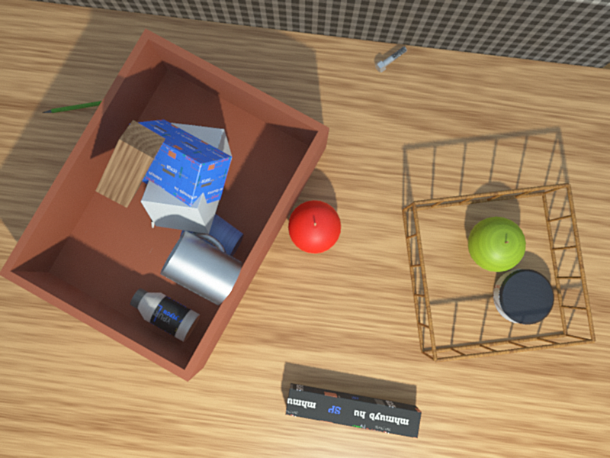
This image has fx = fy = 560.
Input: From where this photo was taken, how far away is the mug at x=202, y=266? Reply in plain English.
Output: Maybe 74.2 centimetres.
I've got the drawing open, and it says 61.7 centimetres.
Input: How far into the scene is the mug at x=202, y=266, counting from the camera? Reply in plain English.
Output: You said it's 61.7 centimetres.
